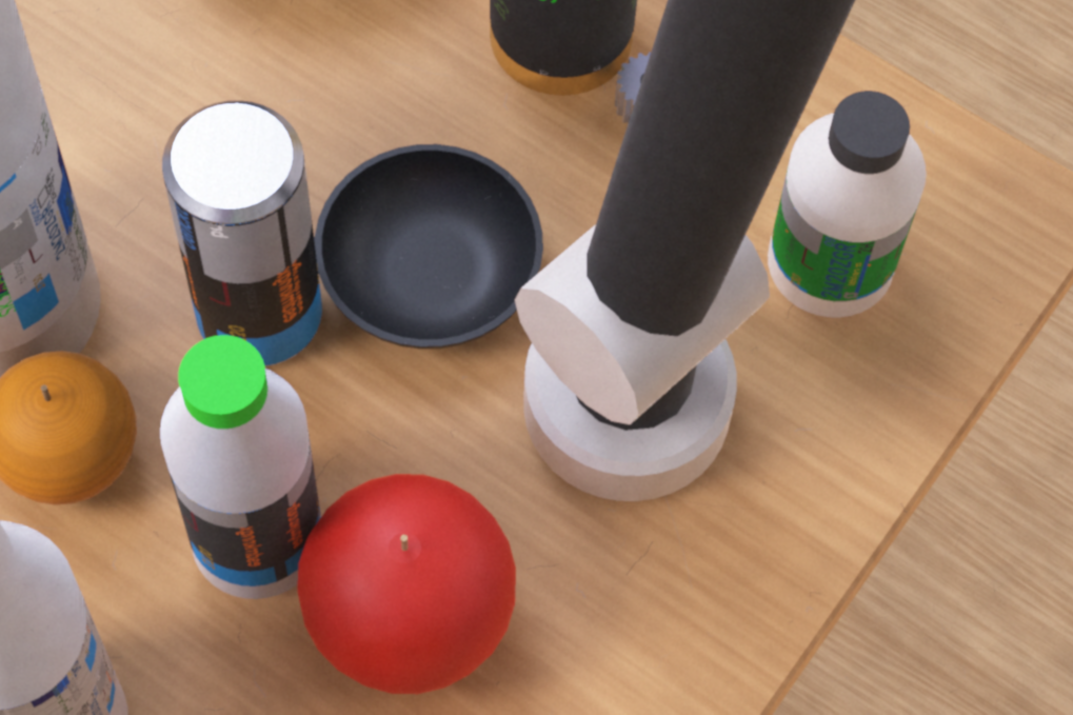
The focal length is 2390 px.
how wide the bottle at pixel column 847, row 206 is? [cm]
5.2
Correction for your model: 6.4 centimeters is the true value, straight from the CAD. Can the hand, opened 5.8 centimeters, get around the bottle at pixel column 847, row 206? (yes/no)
No.
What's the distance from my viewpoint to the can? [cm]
108.2
